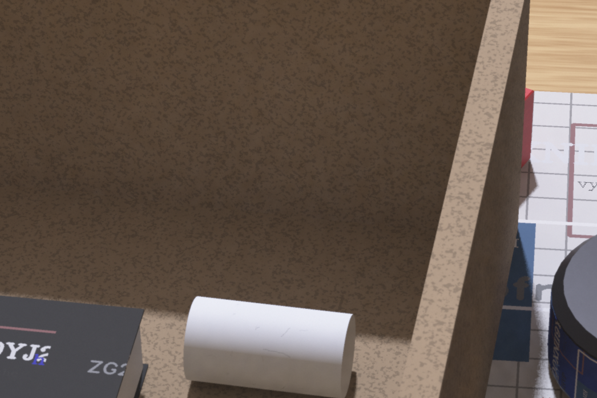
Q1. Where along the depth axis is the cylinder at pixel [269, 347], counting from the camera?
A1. 829 mm

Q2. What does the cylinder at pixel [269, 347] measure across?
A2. 29 mm

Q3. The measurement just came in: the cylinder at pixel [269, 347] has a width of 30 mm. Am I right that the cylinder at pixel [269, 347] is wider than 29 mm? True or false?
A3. true

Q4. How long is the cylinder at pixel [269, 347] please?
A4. 61 mm

